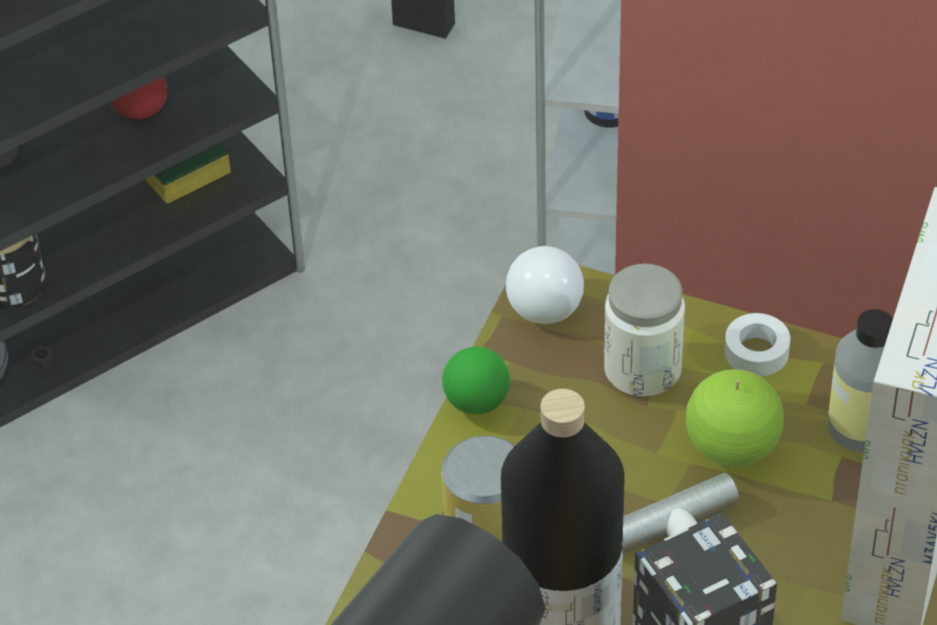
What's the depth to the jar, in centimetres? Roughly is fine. 213
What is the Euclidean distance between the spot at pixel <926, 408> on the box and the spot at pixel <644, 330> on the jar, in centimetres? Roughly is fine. 36
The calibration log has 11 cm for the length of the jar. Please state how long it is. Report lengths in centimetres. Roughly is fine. 11
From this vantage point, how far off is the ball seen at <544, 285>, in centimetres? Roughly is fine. 215
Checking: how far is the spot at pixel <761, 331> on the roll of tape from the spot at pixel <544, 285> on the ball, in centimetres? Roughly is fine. 19
